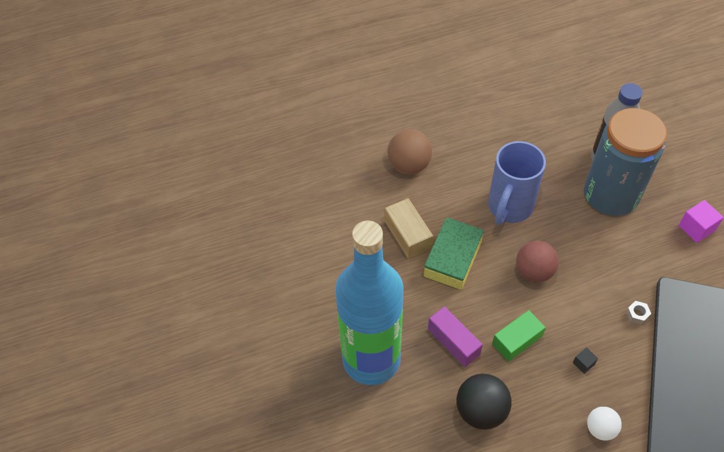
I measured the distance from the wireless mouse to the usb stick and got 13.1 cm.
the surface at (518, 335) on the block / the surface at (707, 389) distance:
24.1 cm.
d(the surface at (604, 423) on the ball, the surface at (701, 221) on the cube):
34 cm.
